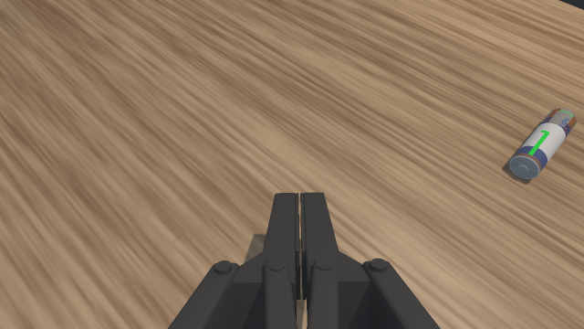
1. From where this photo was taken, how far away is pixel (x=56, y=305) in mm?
Around 151mm.
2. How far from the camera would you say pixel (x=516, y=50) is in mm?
Around 261mm.
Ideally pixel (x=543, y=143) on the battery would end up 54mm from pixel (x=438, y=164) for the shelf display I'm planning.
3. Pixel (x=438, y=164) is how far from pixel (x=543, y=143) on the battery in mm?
Around 52mm.
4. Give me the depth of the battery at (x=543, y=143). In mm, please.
Around 190mm.
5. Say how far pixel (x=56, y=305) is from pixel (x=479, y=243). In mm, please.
Around 185mm.
